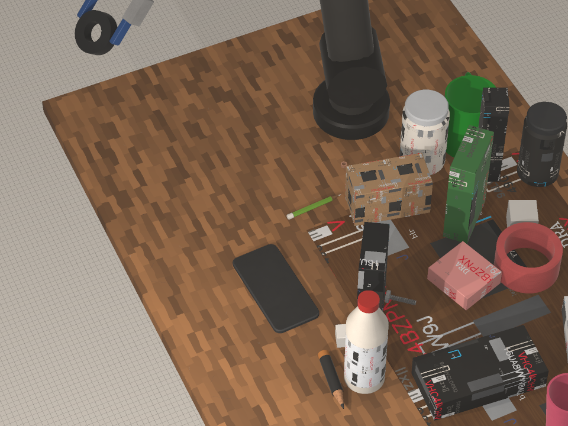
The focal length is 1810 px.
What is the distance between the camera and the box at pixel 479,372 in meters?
The box at pixel 479,372 sits 2.59 meters from the camera.
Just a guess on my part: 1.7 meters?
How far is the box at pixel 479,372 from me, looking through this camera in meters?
The camera depth at the box at pixel 479,372 is 2.59 meters.
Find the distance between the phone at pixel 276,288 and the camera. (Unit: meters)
The range from the camera to the phone at pixel 276,288 is 2.73 meters.
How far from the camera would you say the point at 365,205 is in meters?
The point at 365,205 has a depth from the camera of 2.78 meters.
